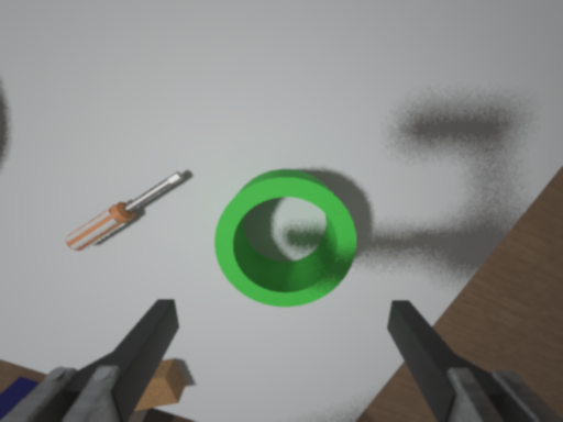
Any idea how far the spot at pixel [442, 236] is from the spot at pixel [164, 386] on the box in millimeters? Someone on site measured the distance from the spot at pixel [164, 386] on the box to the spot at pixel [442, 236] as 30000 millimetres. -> 30000 millimetres can't be right. It looks like about 317 millimetres.
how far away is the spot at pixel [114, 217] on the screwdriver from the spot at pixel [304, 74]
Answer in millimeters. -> 192 millimetres
